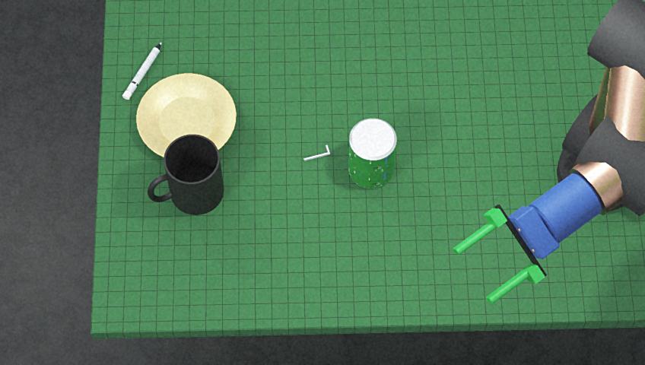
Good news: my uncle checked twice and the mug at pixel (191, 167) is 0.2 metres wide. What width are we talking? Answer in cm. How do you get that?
Physical size = 20.0 cm (from the question)
So the width is 20.0 cm.
